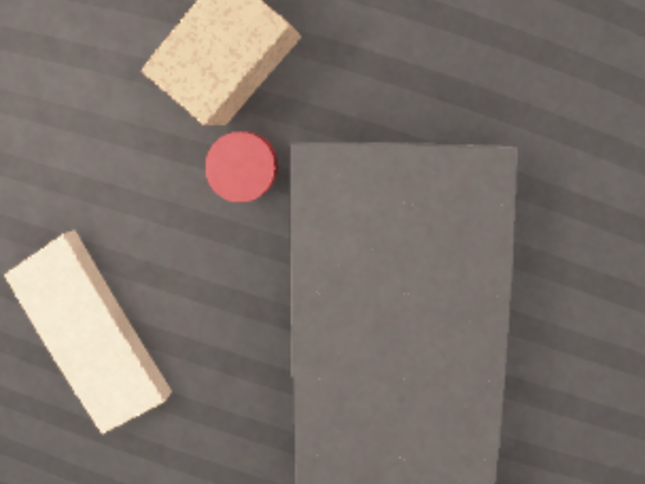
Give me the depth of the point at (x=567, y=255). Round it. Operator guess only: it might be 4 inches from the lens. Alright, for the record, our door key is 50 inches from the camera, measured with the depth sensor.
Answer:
18 inches
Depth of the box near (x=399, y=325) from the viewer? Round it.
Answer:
17 inches
